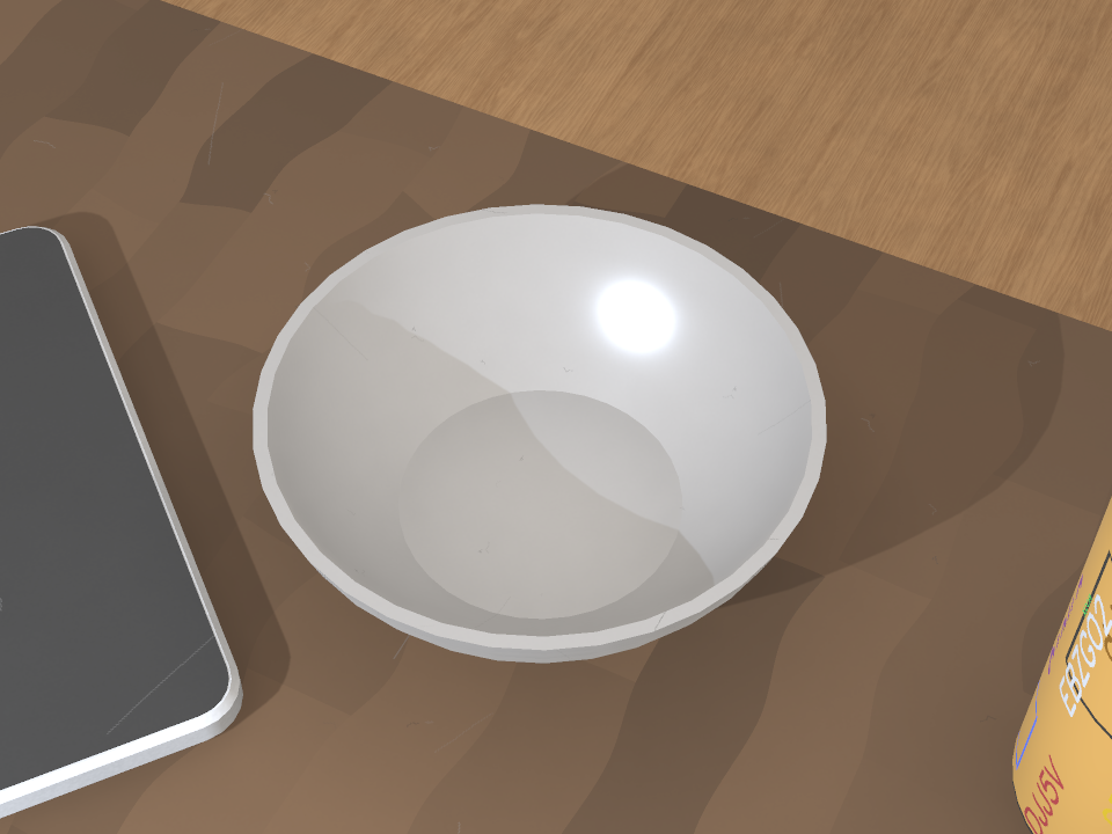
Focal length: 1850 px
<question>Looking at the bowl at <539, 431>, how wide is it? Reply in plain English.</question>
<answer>The width of the bowl at <539, 431> is 11.8 centimeters.</answer>
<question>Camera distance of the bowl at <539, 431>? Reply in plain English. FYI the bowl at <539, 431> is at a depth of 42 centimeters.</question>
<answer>The bowl at <539, 431> has a depth from the camera of 42 centimeters.</answer>
